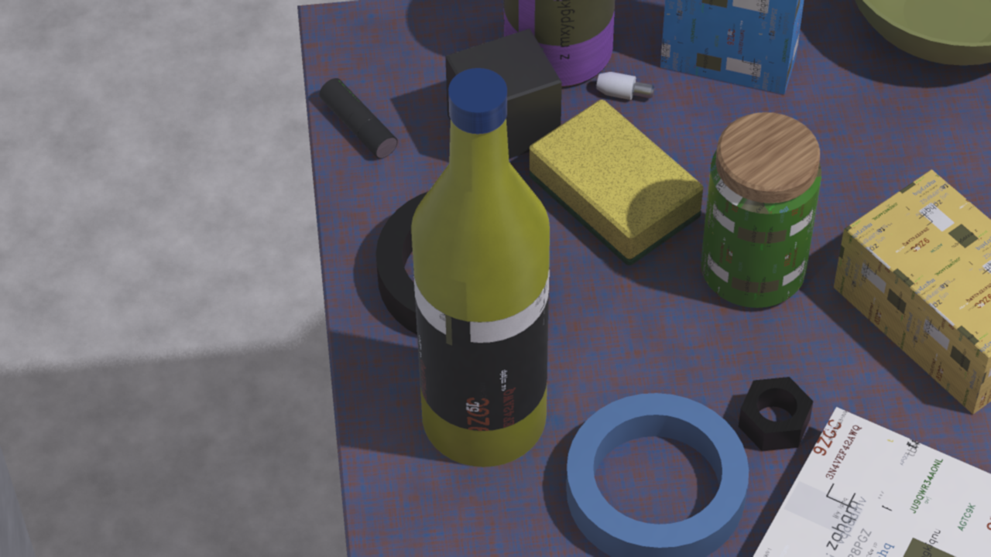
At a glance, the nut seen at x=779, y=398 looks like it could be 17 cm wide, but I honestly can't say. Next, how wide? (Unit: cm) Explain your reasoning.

Distance from the camera ≈ 145.0 cm
Edge pixels: (744, 400), (806, 427)
Apparent size = √((806 - 744)² + (427 - 400)²) = 68 px
Focal length ≈ 2420 px
Real size = distance from the camera · apparent size / focal length = 145.0 · 68 / 2420 = 4.1 cm
